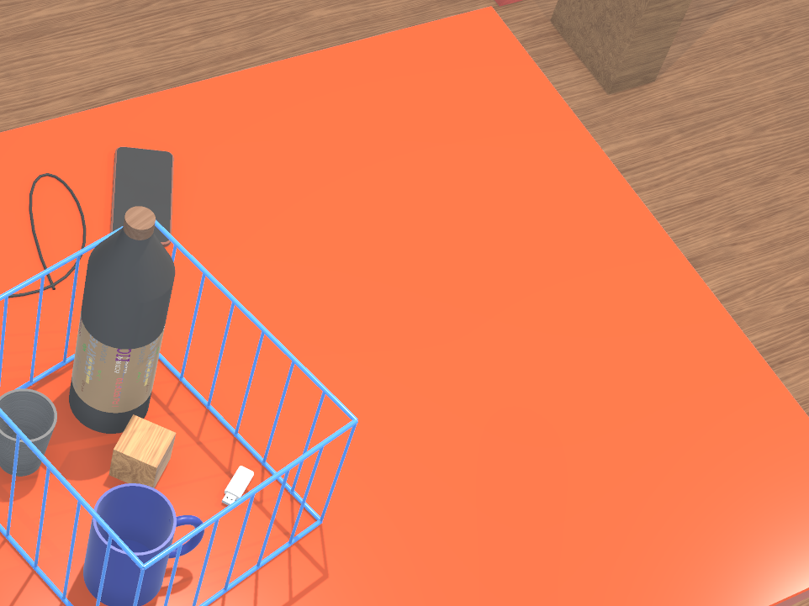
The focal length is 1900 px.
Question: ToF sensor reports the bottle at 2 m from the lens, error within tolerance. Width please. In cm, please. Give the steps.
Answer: Distance from the camera = 200.0 cm (as stated)
Edges: (81, 313), (164, 325)
Apparent span = sqrt((164 - 81)^2 + (325 - 313)^2) = 84 px
Physical span = distance from the camera * apparent span / focal length = 200.0 * 84 / 1900 = 8.8 cm
